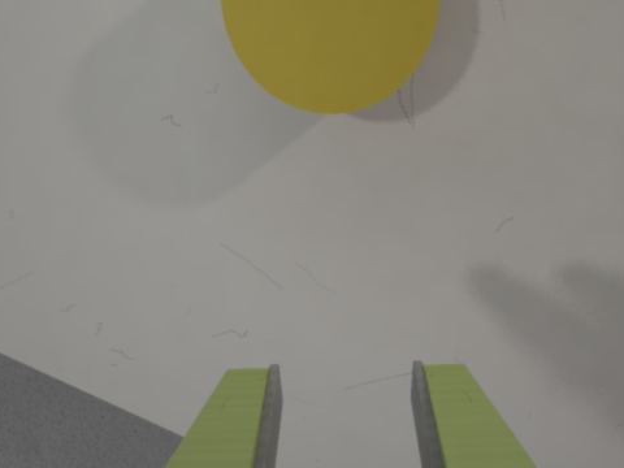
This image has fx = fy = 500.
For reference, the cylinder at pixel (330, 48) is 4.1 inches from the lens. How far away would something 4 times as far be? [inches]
16.4
